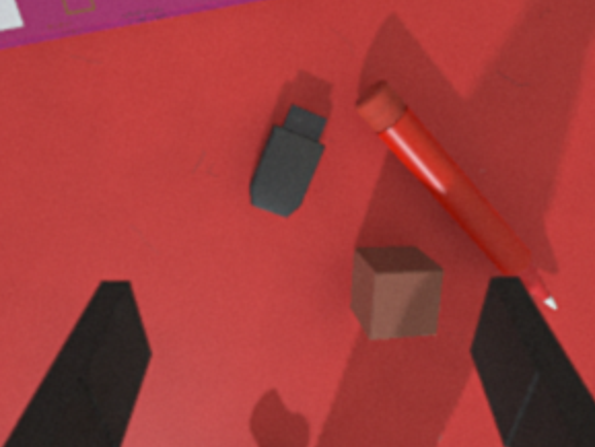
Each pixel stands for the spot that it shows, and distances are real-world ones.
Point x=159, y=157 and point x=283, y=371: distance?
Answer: 10.2 cm
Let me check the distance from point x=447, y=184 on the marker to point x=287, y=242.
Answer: 6.5 cm
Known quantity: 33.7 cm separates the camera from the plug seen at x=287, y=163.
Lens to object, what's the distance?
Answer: 33.7 cm
